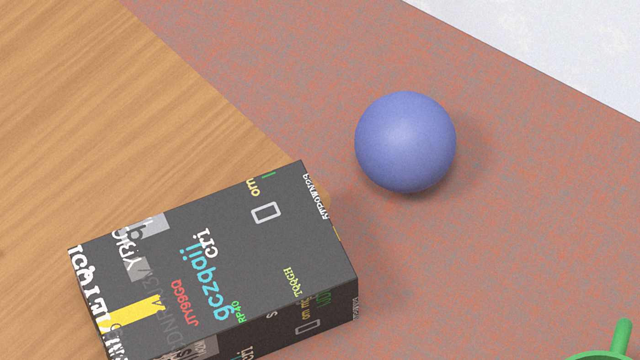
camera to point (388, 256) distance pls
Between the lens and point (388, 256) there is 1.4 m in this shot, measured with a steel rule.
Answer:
1.4 m.
